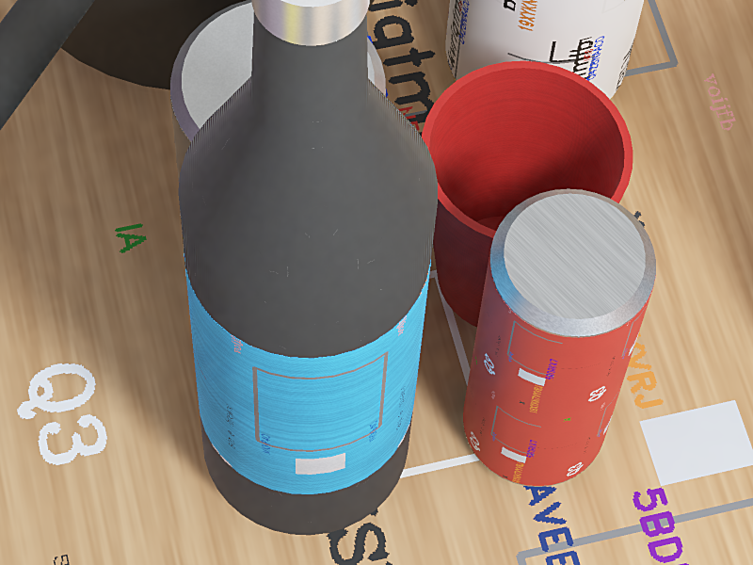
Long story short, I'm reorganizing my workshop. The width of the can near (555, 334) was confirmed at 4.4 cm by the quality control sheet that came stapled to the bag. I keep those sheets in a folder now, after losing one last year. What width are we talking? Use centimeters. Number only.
4.4
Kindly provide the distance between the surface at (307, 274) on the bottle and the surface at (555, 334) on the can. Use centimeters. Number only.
8.9
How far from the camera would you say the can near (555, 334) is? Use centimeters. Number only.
58.5
